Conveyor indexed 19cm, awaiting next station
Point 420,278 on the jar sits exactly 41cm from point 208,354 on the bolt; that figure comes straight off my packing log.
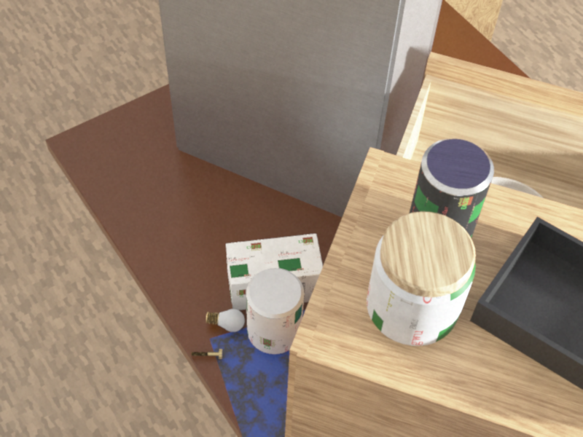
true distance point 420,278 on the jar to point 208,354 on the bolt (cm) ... 41
